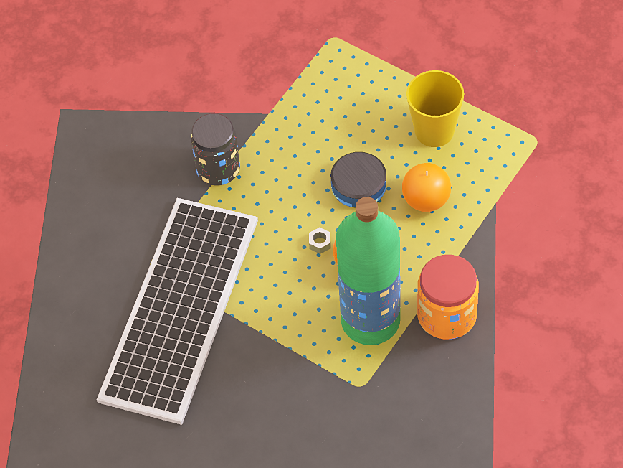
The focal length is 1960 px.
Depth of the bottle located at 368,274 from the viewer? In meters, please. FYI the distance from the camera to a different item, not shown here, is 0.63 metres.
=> 2.69 metres.
